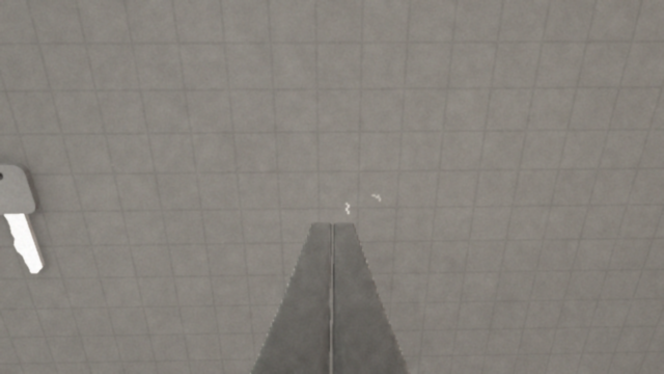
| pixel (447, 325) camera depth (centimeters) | 20.6 |
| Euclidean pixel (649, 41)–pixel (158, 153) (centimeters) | 20 |
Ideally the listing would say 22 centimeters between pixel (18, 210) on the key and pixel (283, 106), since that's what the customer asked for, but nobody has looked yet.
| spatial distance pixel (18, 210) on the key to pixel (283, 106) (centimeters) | 12.3 |
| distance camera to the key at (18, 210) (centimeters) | 17.4 |
